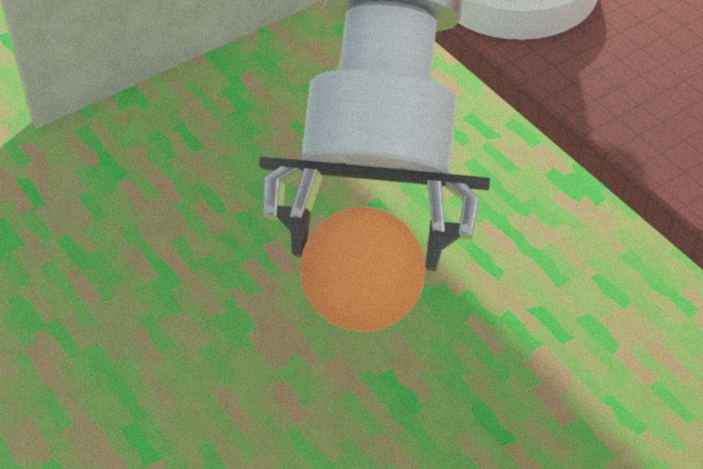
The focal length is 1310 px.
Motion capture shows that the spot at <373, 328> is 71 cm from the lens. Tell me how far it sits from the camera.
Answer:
Depth: 71 cm.
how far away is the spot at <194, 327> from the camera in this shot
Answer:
That's 197 cm.
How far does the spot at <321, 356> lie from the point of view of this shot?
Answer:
The camera is 194 cm from the spot at <321, 356>.
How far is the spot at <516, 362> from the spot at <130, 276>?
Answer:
Straight line: 61 cm.
